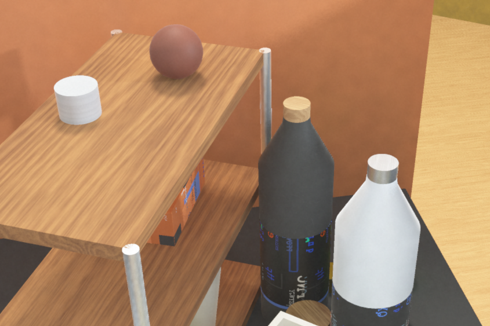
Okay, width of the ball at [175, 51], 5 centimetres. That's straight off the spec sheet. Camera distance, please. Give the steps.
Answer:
Physical size: about 5.0 cm (from the question)
Endpoints: (157, 32), (195, 70)
Size in pixels = sqrt((195 - 157)^2 + (70 - 32)^2) = 54 px
Focal length: about 830 px
Distance = focal length * physical size / size in pixels = 830 * 5.0 / 54 = 76.9 cm
